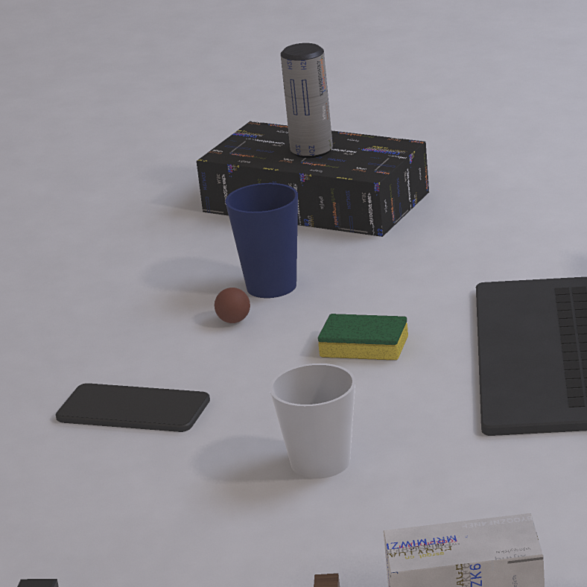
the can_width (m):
0.05
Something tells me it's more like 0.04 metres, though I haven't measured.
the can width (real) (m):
0.05
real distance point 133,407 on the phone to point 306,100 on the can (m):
0.53
